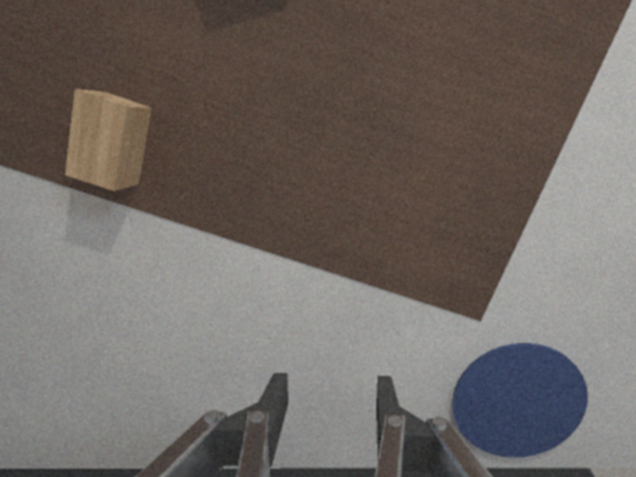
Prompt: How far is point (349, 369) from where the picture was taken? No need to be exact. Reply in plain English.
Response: Its depth is about 32 centimeters.

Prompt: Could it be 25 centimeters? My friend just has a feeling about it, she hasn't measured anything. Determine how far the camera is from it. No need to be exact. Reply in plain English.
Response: Around 32 centimeters.

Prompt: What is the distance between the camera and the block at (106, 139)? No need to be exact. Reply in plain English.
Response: The block at (106, 139) sits about 26 centimeters away.

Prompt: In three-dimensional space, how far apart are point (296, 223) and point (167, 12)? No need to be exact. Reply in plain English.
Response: 15 centimeters

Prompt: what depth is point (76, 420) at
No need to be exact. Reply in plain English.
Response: 37 centimeters from the camera.

